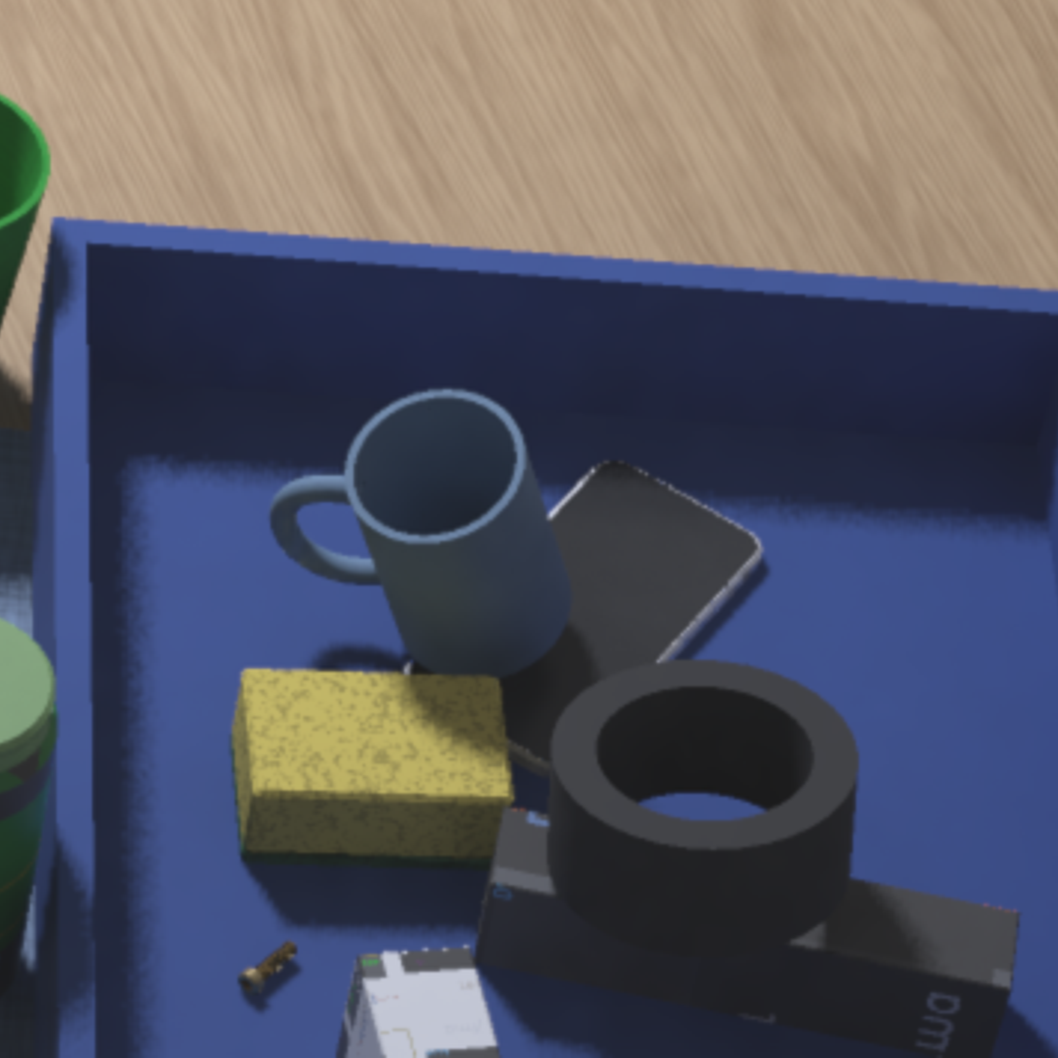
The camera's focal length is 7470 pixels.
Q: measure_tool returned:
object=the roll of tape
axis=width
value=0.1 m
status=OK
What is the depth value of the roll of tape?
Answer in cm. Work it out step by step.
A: Actual size ~ 10.0 cm (from the question)
Opposite edges: (551, 801), (854, 815)
Size in the image = sqrt((854 - 551)**2 + (815 - 801)**2) = 303 px
Depth = focal length * actual size / size in the image = 7470 * 10.0 / 303 = 246.5 cm
